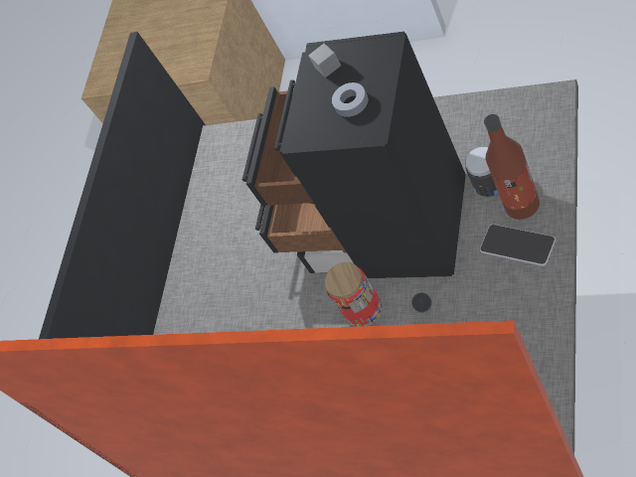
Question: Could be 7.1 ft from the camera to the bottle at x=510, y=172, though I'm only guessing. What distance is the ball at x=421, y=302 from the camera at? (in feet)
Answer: 7 ft

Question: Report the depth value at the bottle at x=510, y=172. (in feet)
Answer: 6.7 ft

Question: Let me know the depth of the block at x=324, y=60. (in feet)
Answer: 6.3 ft

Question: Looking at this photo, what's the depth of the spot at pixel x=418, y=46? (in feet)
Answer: 12.6 ft

